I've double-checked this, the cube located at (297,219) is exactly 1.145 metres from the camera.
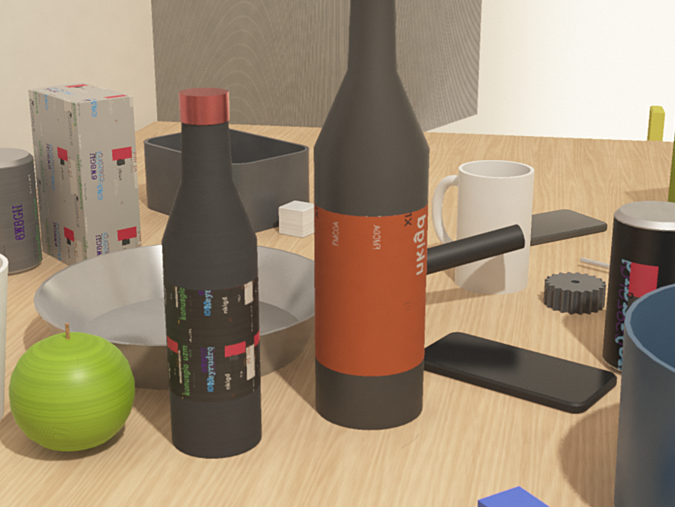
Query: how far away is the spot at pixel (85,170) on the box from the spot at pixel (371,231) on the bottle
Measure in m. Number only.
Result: 0.406
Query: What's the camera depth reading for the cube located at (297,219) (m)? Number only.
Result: 1.145
